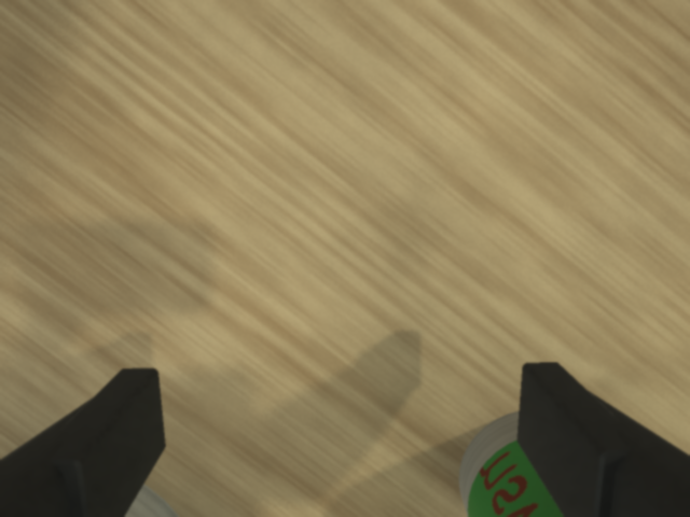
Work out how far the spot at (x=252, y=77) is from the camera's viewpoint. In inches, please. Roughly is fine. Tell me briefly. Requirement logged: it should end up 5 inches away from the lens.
6 inches from the camera.
